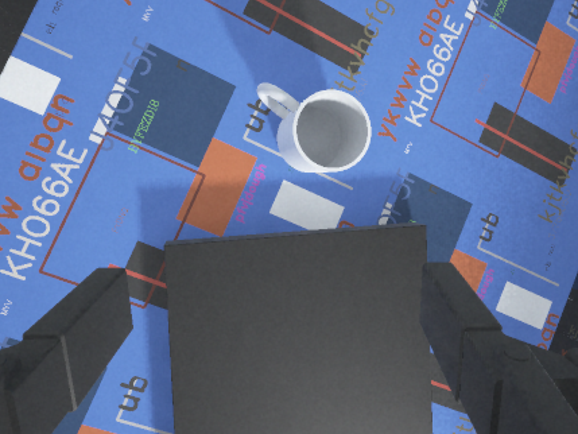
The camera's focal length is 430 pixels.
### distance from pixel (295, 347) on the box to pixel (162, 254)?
15.1 centimetres

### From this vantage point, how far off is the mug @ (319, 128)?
42.6 centimetres

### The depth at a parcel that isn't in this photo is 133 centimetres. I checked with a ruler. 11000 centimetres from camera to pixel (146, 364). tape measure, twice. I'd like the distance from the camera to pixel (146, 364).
It looks closer to 41.9 centimetres, so I'd double-check that 11000 centimetres.

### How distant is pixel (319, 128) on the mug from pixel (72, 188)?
23.2 centimetres

